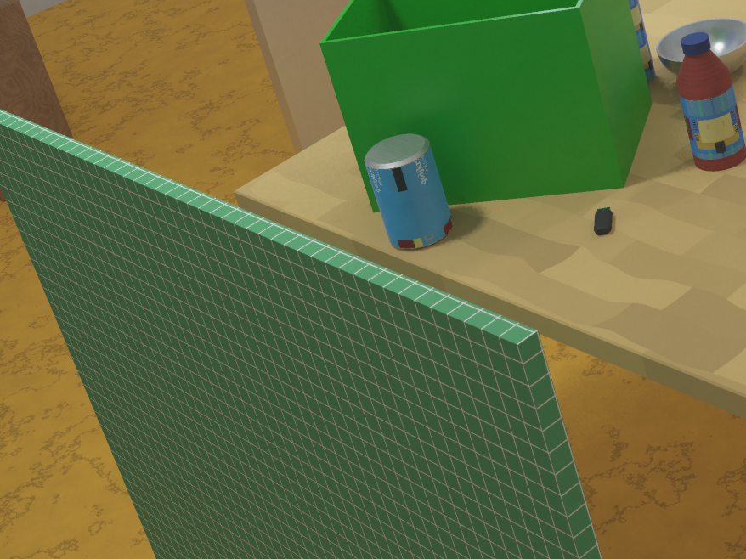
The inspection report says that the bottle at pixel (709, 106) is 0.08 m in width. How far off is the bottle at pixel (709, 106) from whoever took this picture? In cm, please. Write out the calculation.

Physical size ~ 8.0 cm (given)
Edges: (682, 107), (734, 96)
Size in pixels = sqrt((734 - 682)**2 + (107 - 96)**2) = 53 px
Focal length ~ 1770 px
Depth = focal length * physical size / size in pixels = 1770 * 8.0 / 53 = 267.2 cm
